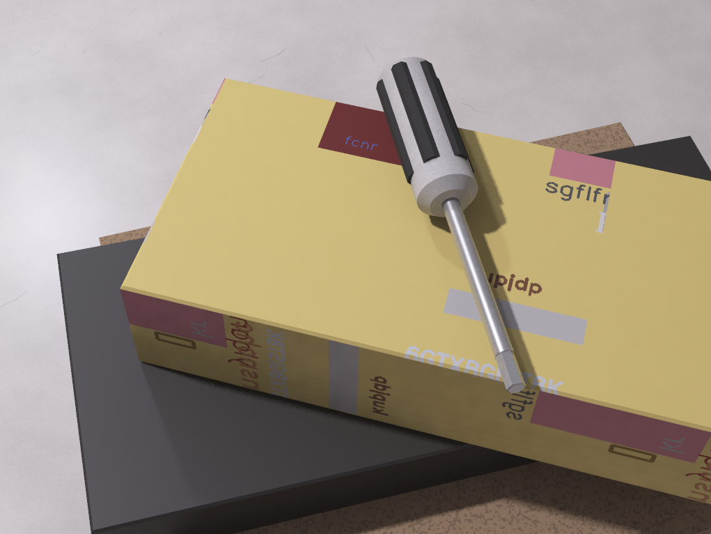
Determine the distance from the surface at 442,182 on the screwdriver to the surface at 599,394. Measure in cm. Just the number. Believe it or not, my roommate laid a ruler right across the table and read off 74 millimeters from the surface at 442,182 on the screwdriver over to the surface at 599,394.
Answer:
7.4
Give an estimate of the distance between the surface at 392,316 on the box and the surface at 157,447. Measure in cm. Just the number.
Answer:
8.2
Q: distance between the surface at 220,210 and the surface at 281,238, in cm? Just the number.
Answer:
2.1
